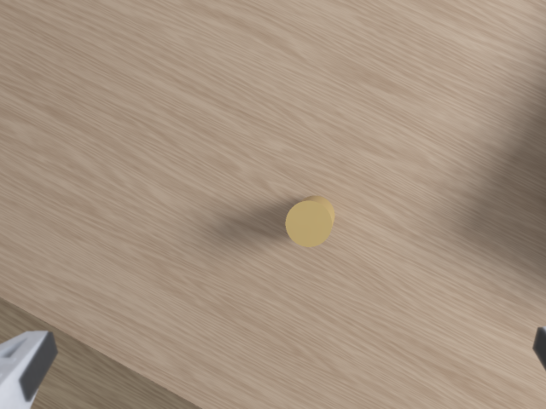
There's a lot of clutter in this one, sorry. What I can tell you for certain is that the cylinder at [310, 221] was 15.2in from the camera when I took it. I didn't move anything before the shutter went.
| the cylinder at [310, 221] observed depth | 15.2in |
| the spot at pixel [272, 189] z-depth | 18in |
